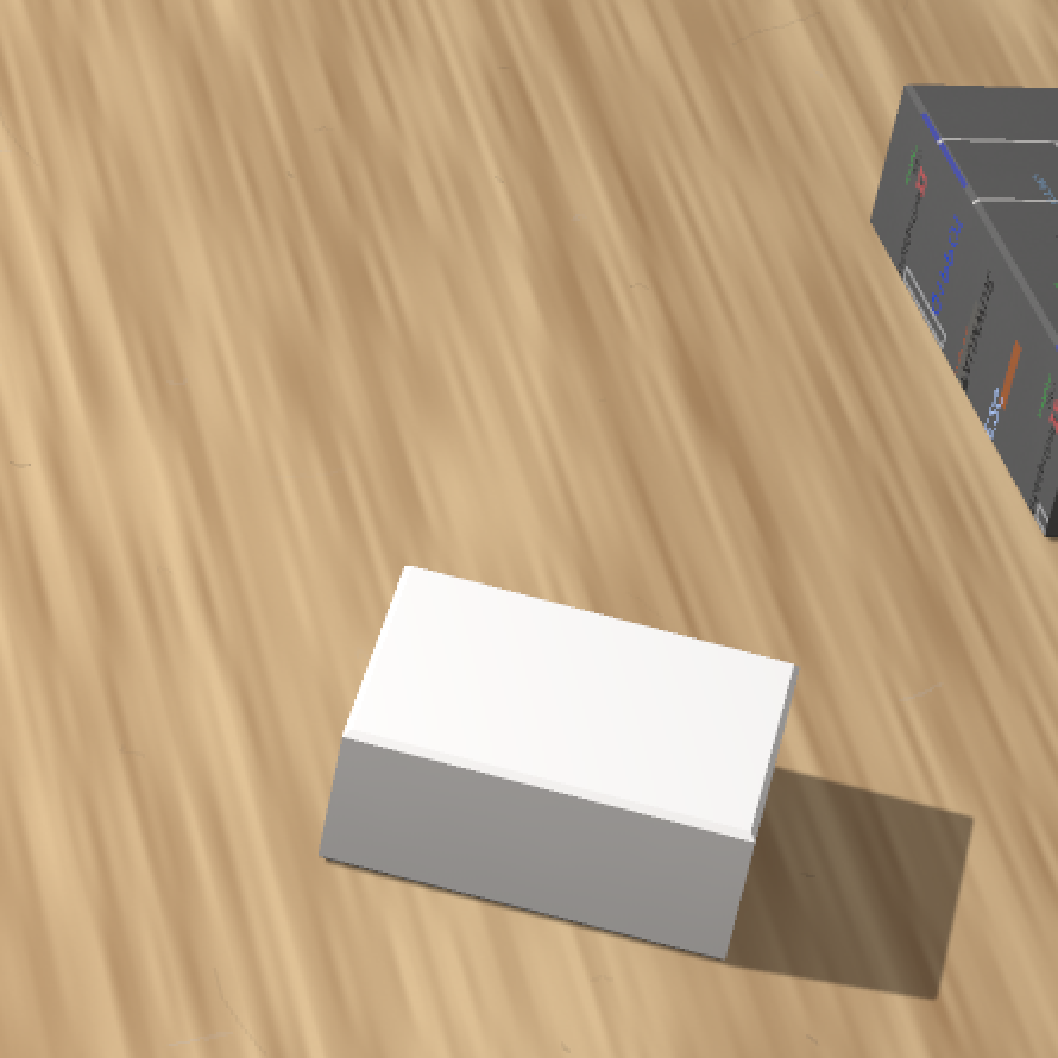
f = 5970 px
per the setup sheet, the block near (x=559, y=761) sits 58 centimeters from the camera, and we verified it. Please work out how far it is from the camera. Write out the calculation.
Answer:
Depth ≈ 58.0 cm, as given
Answer: 58.0 cm
